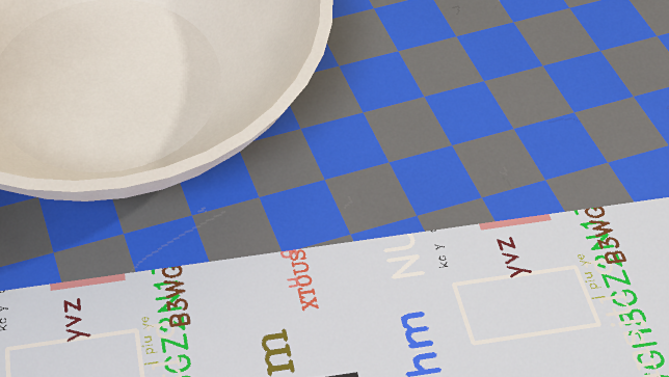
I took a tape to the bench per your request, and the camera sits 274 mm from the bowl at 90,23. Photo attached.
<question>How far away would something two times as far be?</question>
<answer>548 mm</answer>
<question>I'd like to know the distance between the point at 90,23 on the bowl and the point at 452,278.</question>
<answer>123 mm</answer>
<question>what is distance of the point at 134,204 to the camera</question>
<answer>244 mm</answer>
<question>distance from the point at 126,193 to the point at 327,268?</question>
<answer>53 mm</answer>
